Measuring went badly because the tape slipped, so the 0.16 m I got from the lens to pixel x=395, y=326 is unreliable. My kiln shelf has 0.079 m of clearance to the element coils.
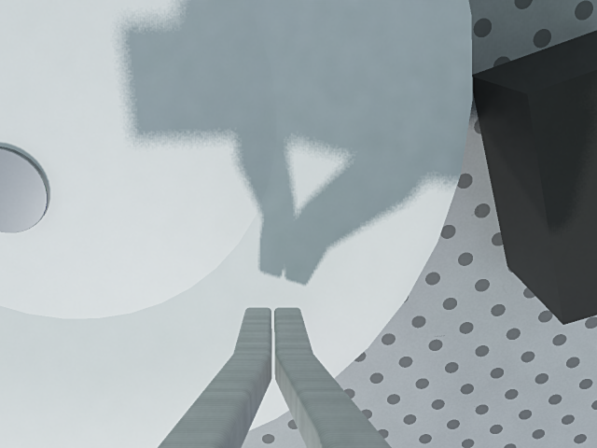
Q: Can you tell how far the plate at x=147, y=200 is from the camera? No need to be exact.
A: About 0.14 m
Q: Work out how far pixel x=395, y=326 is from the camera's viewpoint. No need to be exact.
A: About 0.17 m
